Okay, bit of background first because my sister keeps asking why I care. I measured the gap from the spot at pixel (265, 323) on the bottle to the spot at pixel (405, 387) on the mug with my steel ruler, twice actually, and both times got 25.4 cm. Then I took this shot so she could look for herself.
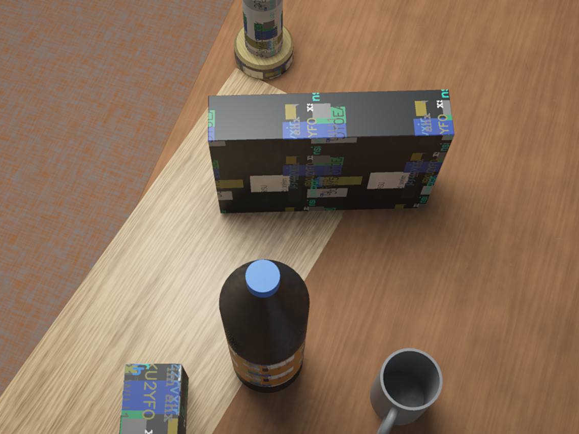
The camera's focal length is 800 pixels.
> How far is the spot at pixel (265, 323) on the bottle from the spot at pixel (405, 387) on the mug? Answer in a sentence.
The segment joining the spot at pixel (265, 323) on the bottle and the spot at pixel (405, 387) on the mug has a length of 25.4 cm.
